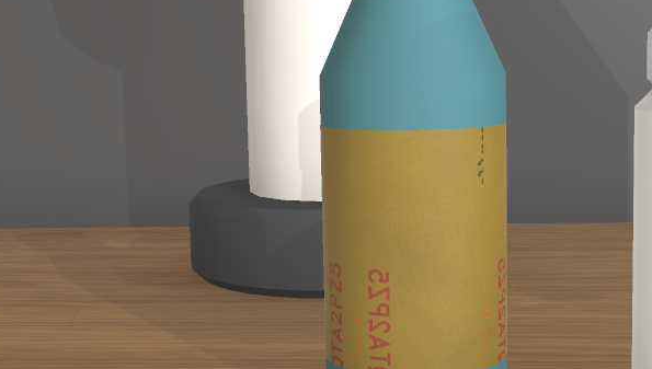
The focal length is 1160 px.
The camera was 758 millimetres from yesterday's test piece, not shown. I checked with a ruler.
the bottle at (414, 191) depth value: 288 millimetres
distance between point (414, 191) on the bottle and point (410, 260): 18 millimetres
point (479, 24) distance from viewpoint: 299 millimetres
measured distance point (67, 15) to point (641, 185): 419 millimetres
